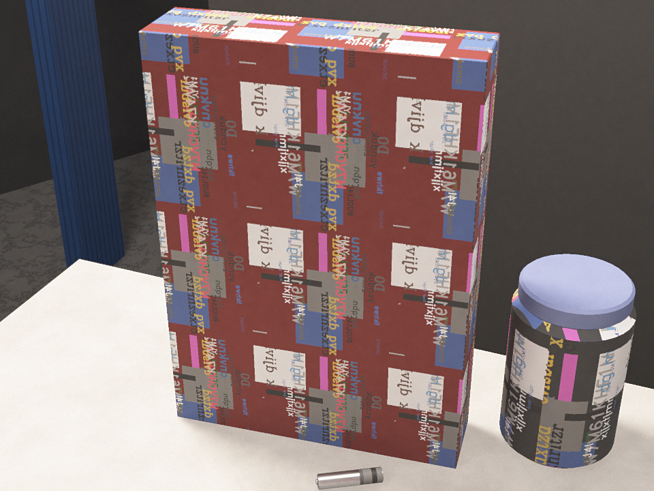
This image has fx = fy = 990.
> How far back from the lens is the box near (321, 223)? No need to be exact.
About 61 cm from the camera.
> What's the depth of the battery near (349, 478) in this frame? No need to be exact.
The depth is 66 cm.
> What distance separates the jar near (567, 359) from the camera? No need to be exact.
Estimated at 63 cm.
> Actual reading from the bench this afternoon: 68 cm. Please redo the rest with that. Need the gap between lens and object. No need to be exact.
68 cm, going by the figure you gave.
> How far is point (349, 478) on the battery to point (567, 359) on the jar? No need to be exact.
Straight line: 18 cm.
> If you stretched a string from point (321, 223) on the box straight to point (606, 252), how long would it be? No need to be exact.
I get 57 cm.
